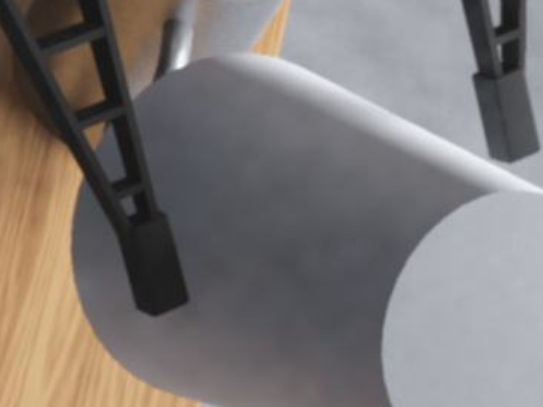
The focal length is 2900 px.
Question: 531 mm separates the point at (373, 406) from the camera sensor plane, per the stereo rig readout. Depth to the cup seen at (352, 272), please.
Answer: 531 mm

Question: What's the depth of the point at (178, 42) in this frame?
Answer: 866 mm

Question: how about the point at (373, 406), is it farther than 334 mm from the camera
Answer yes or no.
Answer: yes

